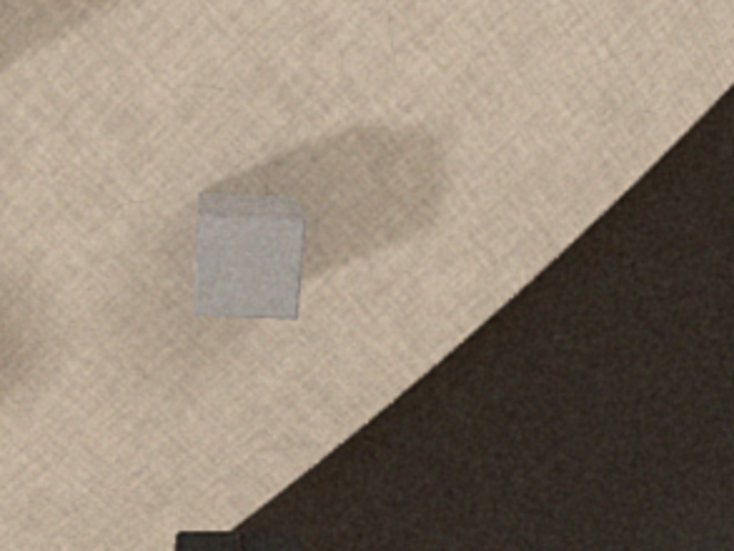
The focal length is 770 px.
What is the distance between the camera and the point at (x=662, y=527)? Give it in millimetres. about 414 millimetres
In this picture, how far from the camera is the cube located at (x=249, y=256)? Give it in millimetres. about 312 millimetres
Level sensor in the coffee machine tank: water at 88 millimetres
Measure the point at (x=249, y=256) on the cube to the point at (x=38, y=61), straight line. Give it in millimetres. about 130 millimetres
